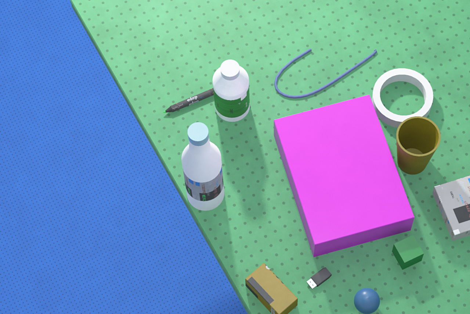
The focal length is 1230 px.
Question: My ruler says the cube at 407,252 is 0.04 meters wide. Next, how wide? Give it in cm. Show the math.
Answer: Actual size = 4.0 cm (from the question)
There's nothing to calculate: the width is 4.0 cm.
